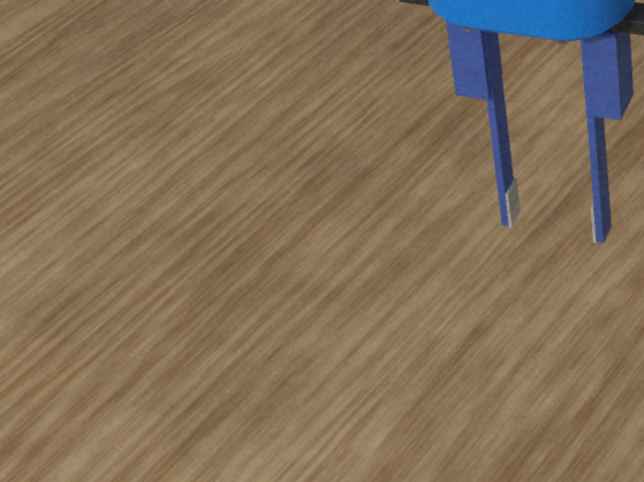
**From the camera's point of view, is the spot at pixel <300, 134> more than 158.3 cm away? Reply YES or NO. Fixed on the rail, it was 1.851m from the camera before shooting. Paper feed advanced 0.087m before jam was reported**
YES.

